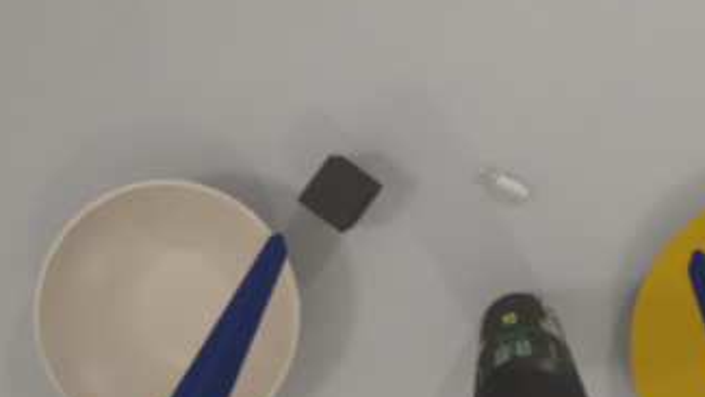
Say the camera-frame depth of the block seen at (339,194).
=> 37.1 centimeters, roughly.
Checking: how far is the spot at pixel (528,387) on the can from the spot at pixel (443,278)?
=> My estimate is 14.4 centimeters.
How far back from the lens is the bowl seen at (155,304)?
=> Looks like 43.9 centimeters.
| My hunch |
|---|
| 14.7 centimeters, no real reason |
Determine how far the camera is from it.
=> Roughly 43.9 centimeters.
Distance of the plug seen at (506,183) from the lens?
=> That's 37 centimeters.
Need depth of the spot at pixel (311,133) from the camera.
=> The depth is 40.9 centimeters.
